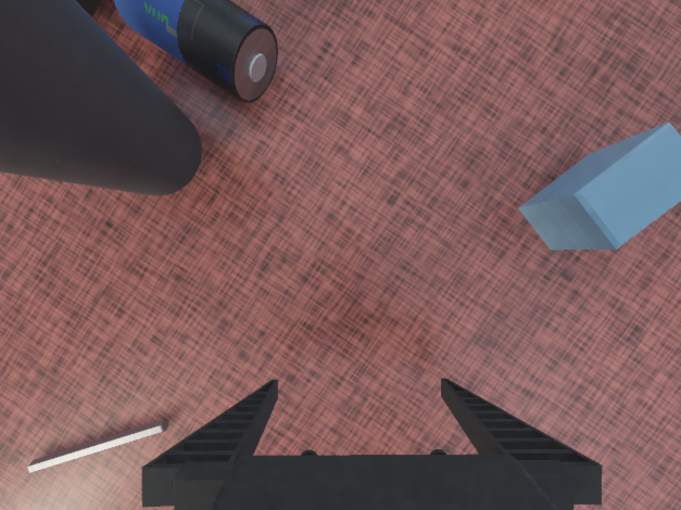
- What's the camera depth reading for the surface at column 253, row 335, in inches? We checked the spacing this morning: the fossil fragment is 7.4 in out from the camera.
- 5.6 in
